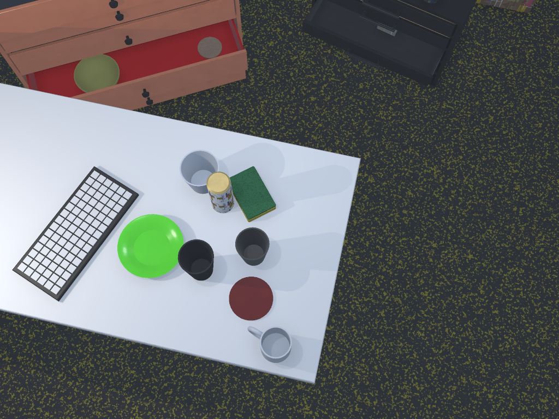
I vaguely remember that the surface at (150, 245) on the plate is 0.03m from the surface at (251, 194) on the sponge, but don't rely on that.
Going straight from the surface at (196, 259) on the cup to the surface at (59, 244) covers 0.31m.
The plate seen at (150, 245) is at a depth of 1.53m.
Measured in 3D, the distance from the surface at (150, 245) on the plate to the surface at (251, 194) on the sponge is 0.26m.
